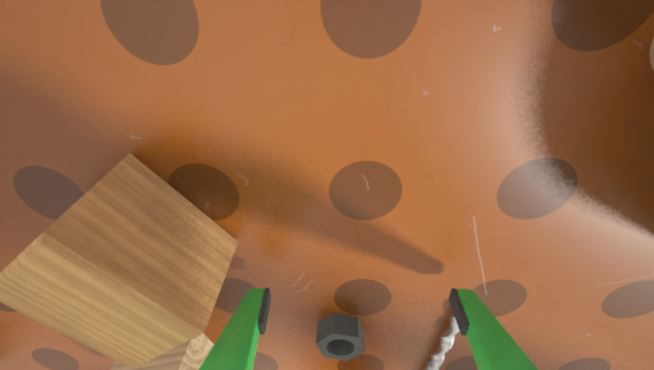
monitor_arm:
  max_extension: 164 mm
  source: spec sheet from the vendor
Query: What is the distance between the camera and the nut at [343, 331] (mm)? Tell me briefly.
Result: Somewhere near 144 mm.
